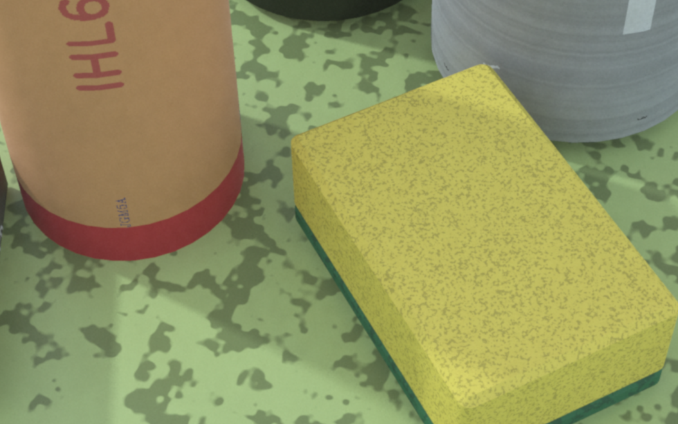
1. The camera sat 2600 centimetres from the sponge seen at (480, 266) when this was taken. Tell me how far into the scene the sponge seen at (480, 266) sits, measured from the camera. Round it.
It looks closer to 37 centimetres, so I'd double-check that 2600 centimetres.
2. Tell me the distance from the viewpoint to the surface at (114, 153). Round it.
38 centimetres.
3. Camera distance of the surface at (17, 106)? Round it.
37 centimetres.
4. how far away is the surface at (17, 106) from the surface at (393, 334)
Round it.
11 centimetres.
